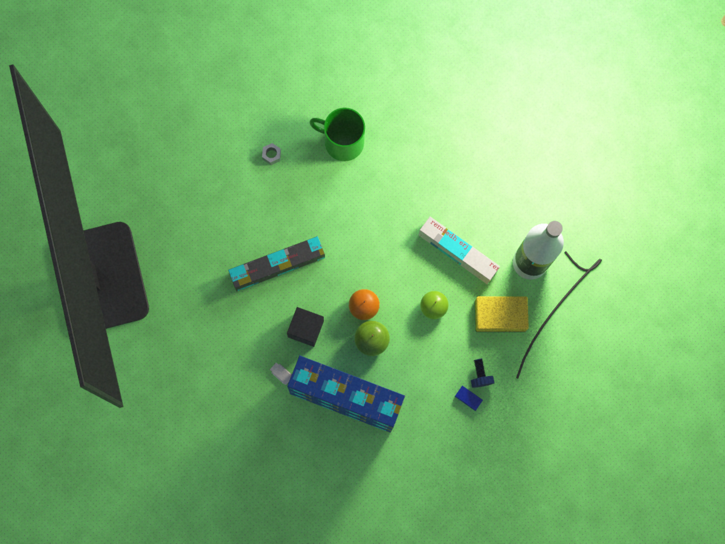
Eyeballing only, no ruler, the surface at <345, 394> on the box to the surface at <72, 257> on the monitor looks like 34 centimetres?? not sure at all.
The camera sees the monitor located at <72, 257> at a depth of 221 centimetres.
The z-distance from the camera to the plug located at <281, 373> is 249 centimetres.
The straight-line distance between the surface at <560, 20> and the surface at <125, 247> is 109 centimetres.
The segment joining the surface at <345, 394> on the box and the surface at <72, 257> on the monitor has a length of 59 centimetres.
